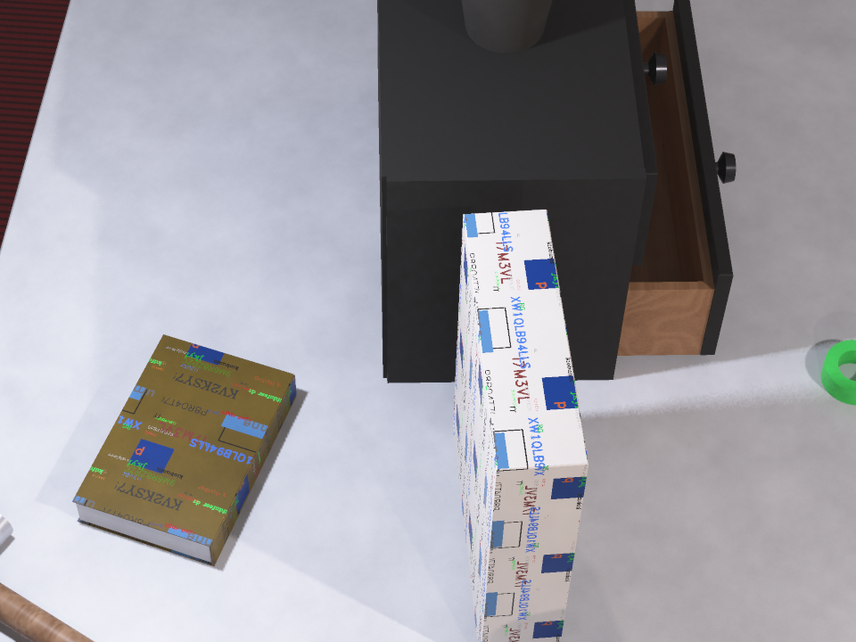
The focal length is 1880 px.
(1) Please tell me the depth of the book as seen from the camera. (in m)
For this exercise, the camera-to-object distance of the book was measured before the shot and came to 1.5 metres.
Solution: 1.5 metres.
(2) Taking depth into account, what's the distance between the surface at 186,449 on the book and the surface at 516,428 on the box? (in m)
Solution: 0.37 metres.
